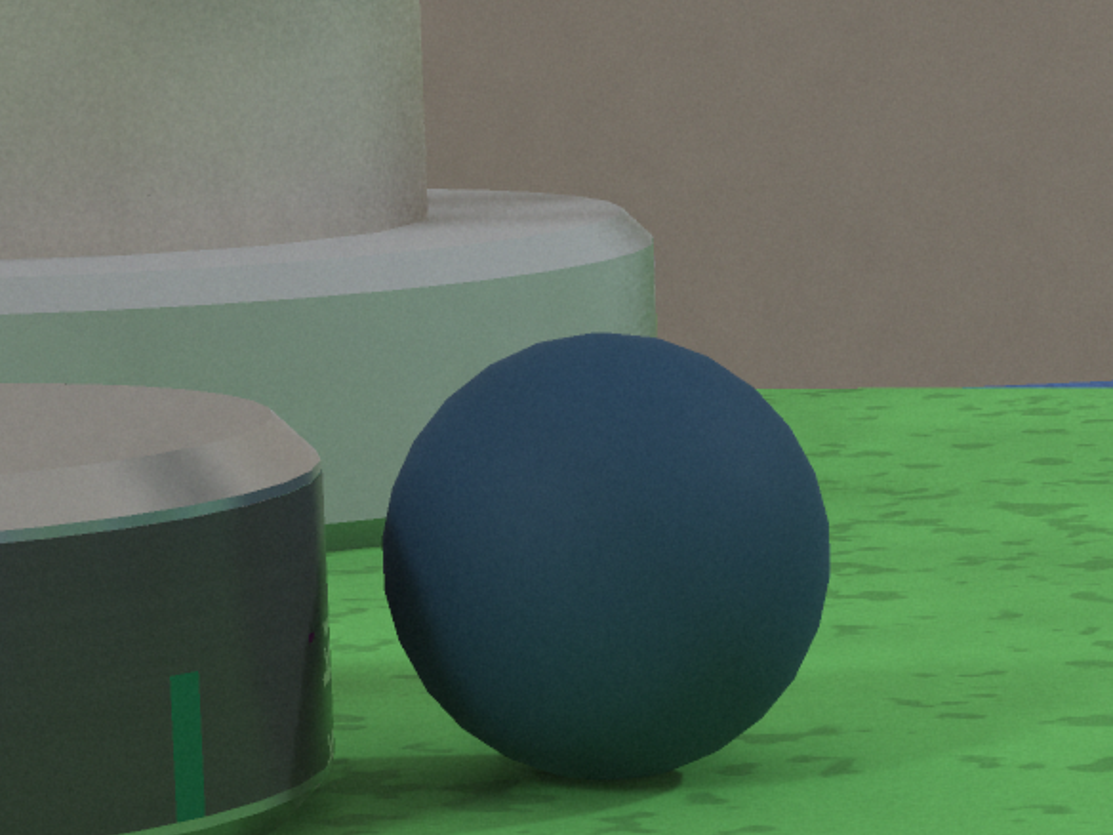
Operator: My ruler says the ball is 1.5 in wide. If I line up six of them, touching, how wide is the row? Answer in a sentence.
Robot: It works out to 9 in.
